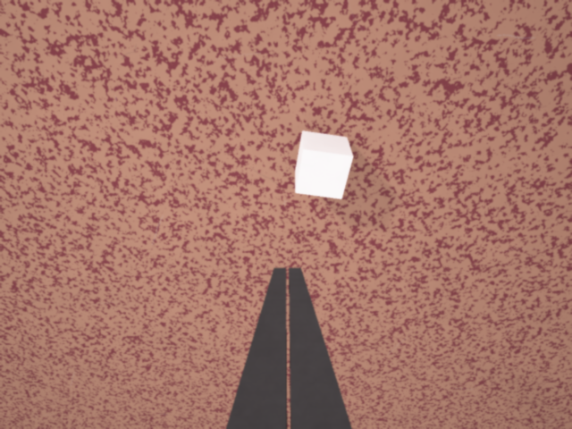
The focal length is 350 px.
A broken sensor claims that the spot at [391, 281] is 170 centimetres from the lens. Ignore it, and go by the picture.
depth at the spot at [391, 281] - 26.7 centimetres
